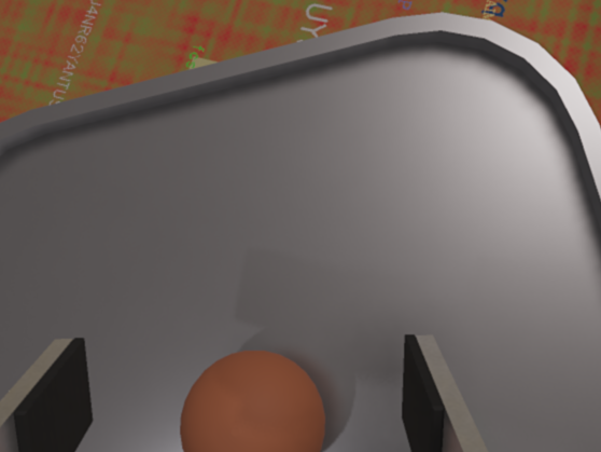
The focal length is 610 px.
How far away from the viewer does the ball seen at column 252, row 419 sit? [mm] 164 mm
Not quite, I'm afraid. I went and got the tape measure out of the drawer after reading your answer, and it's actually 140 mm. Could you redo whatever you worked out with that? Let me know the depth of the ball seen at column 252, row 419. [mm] 140 mm
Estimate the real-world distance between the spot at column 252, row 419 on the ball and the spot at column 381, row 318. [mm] 52 mm
